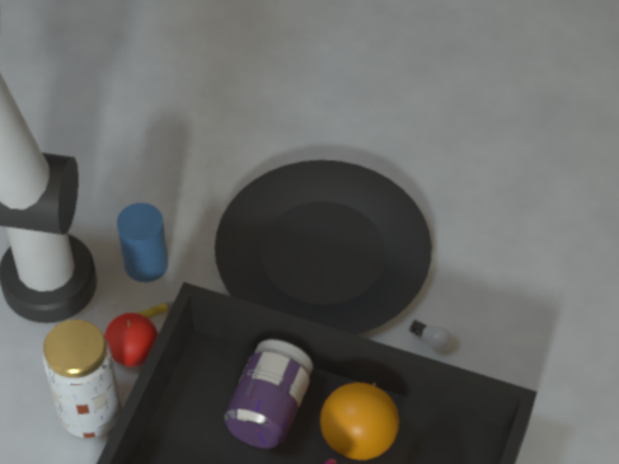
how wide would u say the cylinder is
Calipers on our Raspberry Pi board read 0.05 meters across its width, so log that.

roughly 0.05 meters

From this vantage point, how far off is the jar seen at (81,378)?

roughly 1.6 meters

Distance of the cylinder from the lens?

roughly 1.74 meters

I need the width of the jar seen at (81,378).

roughly 0.07 meters

